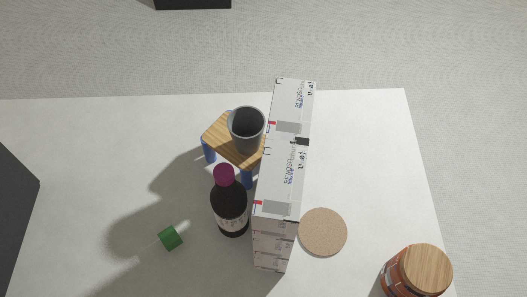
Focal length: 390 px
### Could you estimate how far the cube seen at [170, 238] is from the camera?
Maybe 70.9 cm.

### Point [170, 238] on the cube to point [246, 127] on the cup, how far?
Roughly 24.3 cm in a straight line.

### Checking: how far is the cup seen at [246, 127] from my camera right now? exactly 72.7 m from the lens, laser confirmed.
I think there's been a mix-up: it looks like 72.7 cm, not 72.7 m.

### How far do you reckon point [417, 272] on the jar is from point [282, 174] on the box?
About 28.8 cm apart.

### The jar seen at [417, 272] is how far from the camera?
I'd say 59.5 cm.

